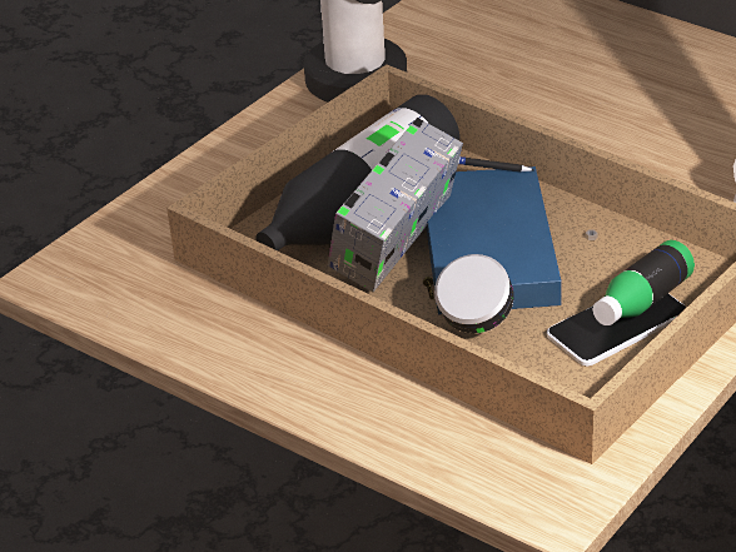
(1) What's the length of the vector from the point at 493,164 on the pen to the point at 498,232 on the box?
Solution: 0.13 meters
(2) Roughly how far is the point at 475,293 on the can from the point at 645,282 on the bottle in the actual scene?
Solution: 0.19 meters
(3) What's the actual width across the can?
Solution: 0.08 meters
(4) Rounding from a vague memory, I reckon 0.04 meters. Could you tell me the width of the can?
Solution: 0.08 meters
